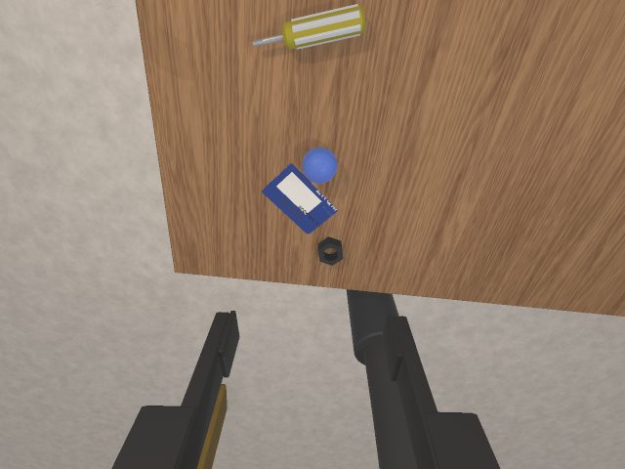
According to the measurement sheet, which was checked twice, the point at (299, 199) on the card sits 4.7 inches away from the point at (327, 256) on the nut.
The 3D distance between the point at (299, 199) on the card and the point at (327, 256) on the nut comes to 4.7 inches.
